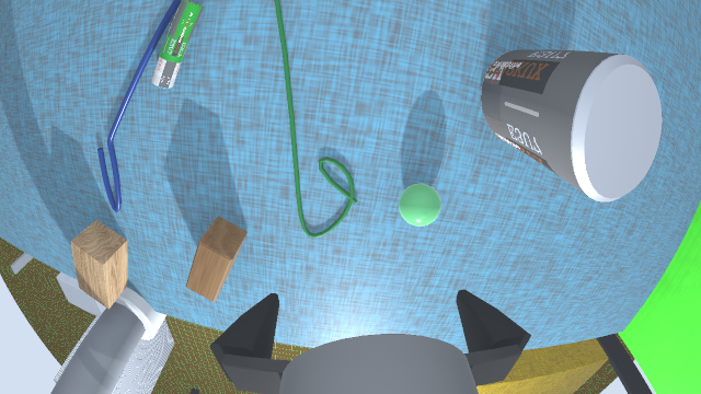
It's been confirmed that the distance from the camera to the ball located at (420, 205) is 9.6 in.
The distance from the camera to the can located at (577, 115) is 4.5 in.
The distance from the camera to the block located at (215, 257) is 10 in.
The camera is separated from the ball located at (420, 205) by 9.6 in.
